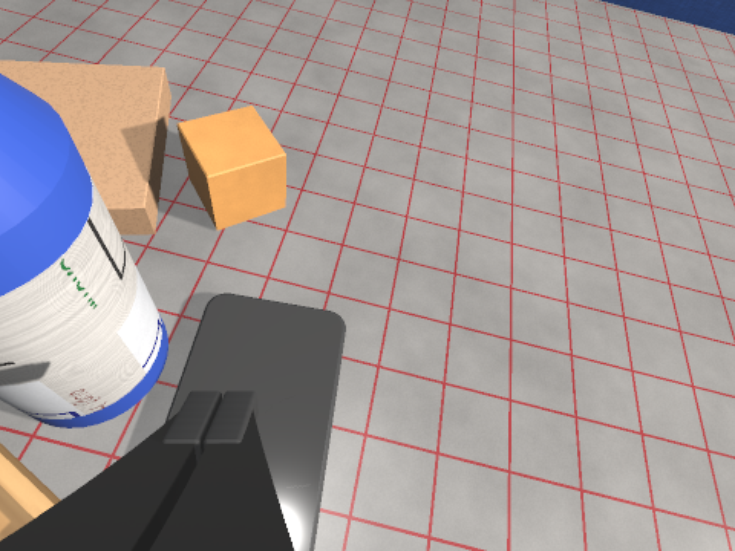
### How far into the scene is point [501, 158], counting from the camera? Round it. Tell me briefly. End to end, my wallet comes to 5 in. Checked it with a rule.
Estimated at 13 in.

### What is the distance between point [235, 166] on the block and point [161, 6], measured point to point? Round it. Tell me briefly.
They're about 10 in apart.

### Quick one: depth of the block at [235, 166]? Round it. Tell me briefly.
Close to 9 in.

